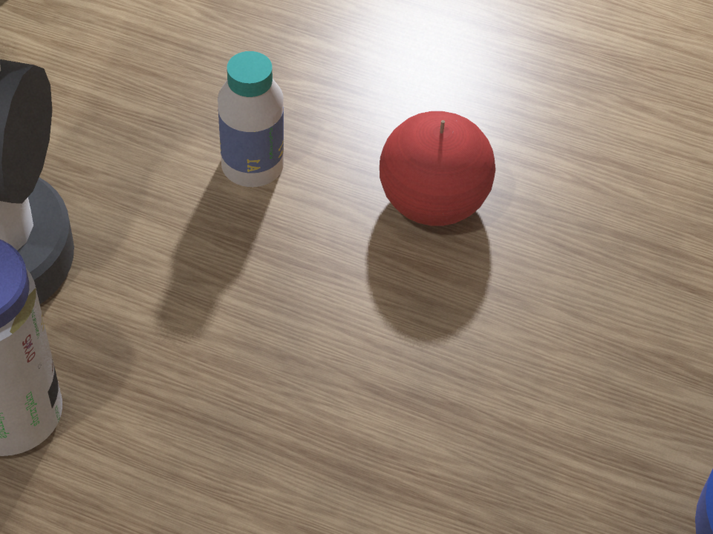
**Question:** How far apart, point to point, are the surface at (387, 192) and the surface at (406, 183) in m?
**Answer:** 0.024

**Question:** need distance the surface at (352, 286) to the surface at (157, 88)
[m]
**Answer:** 0.231

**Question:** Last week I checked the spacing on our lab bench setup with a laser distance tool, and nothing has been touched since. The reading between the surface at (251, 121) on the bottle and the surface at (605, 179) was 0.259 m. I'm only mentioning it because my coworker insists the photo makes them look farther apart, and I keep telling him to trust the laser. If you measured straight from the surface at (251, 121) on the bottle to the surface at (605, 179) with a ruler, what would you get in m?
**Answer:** 0.259

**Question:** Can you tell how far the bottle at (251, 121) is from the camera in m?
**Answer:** 0.952

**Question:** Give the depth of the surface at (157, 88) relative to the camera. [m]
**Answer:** 1.06

